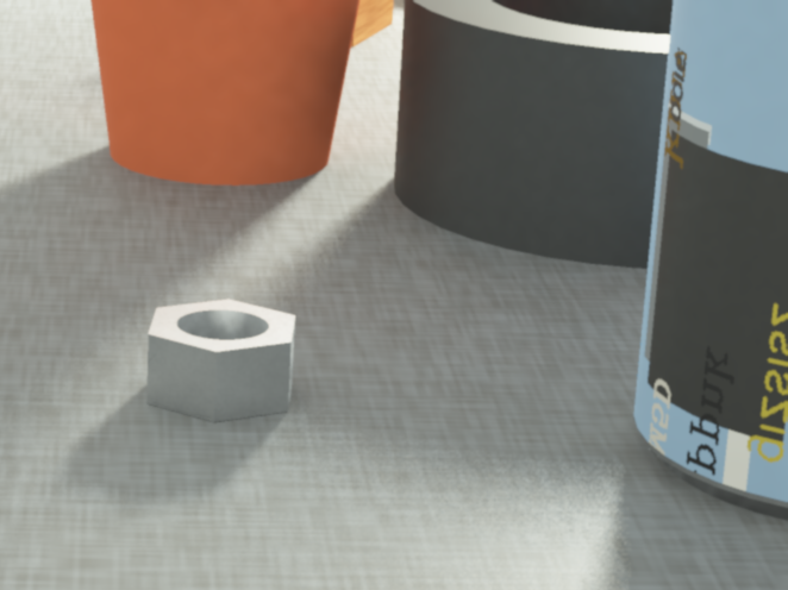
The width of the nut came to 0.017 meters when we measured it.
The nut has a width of 0.017 meters.
